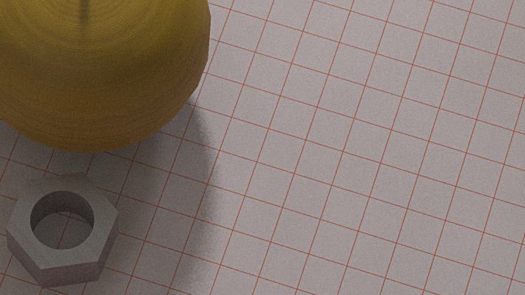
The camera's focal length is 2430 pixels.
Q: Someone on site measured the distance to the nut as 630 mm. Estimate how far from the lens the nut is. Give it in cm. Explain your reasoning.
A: Distance from the camera = 63.0 cm (given)
No estimate is needed, so the answer is 63.0 cm.
